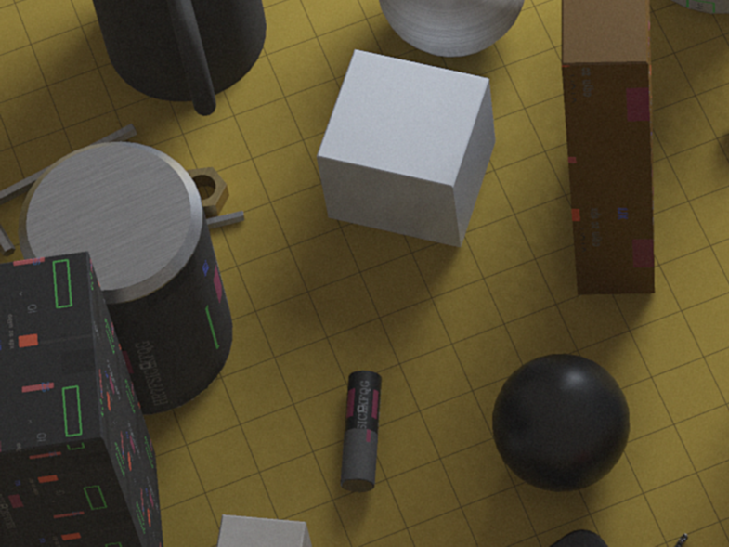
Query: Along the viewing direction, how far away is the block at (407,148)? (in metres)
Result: 1.43 metres
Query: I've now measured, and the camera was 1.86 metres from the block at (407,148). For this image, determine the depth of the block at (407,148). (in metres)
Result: 1.86 metres
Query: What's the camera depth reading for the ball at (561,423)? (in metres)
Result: 1.77 metres
